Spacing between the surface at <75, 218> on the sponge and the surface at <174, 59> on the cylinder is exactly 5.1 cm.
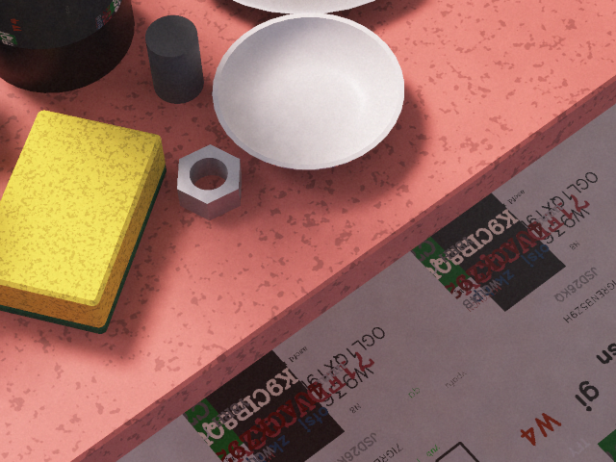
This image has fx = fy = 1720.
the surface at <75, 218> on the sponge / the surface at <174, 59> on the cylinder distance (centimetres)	5.1
